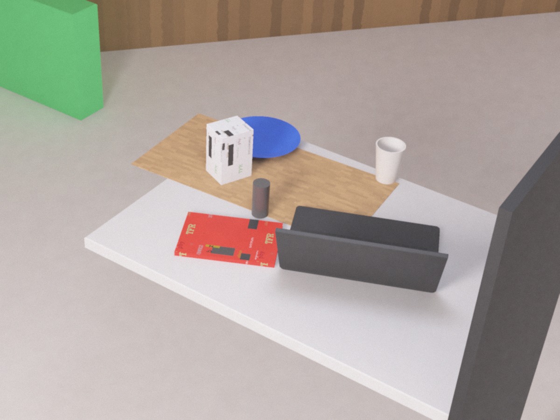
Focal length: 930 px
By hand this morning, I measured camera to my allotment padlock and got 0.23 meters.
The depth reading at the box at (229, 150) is 2.02 meters.
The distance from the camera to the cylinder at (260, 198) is 1.94 meters.
